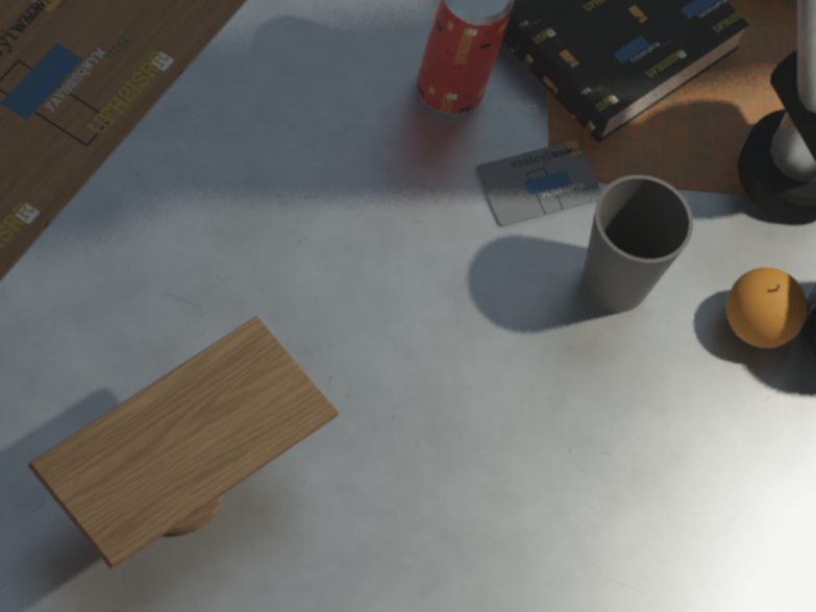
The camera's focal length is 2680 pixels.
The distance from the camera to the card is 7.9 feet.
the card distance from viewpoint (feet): 7.9
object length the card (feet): 0.3
